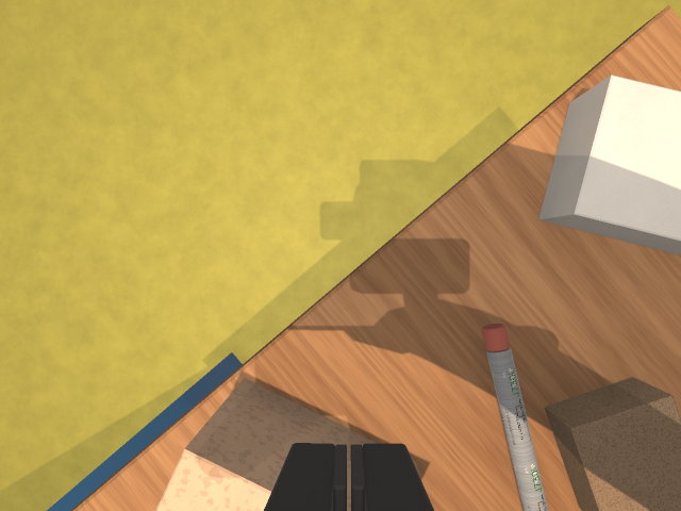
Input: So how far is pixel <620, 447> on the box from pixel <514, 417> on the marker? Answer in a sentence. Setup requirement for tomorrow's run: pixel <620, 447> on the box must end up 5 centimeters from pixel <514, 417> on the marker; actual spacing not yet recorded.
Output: Taking depth into account, pixel <620, 447> on the box and pixel <514, 417> on the marker are 5.1 centimeters apart.
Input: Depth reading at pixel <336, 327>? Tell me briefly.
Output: Pixel <336, 327> is at a depth of 24.2 centimeters.
